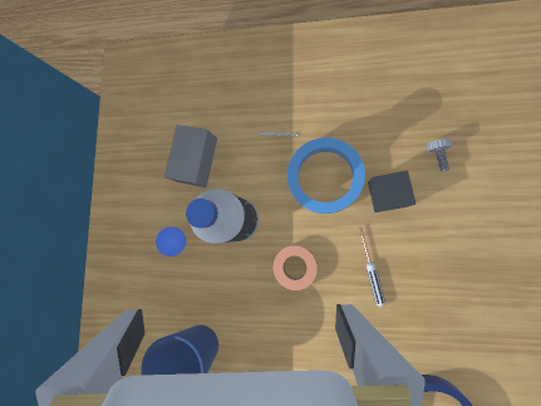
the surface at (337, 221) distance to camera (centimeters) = 45.2
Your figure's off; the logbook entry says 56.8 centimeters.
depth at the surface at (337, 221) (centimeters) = 56.8
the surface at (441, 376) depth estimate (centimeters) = 52.1
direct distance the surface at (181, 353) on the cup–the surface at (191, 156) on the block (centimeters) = 34.7
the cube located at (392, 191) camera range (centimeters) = 50.6
